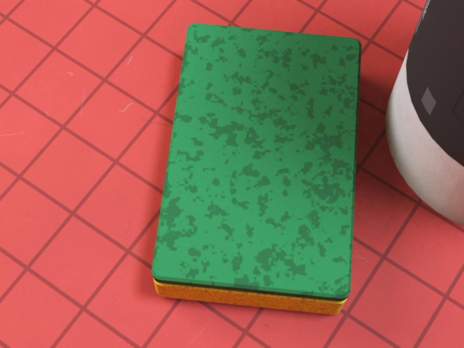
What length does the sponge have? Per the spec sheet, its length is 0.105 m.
0.105 m.

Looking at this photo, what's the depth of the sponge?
0.294 m.

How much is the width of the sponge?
0.067 m.

